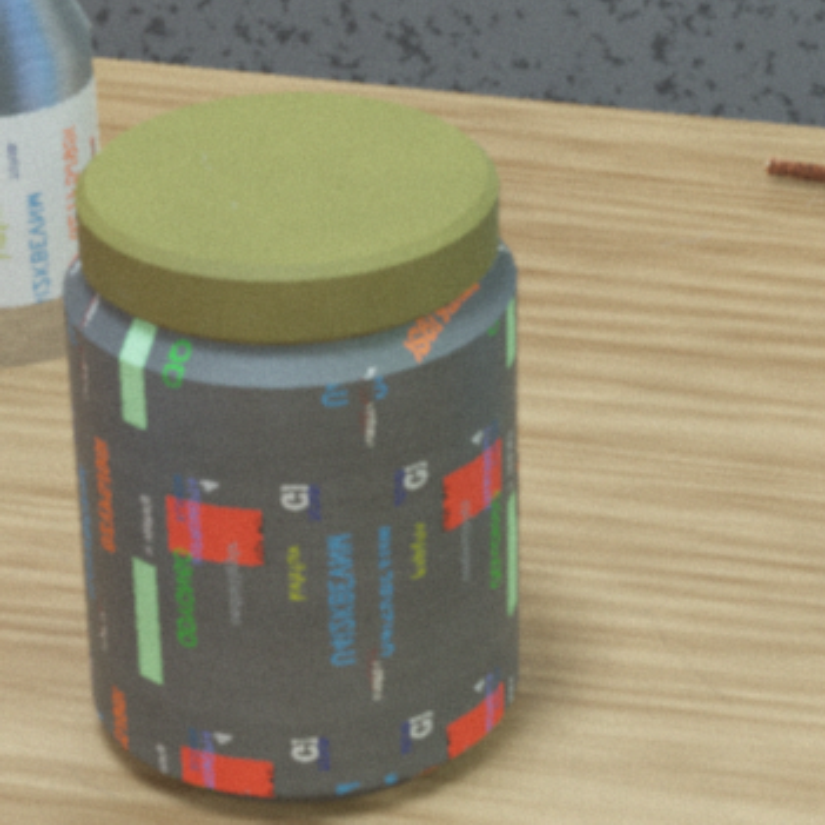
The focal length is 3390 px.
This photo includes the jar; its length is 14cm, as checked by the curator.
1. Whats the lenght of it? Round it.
From what you told me, 14cm.
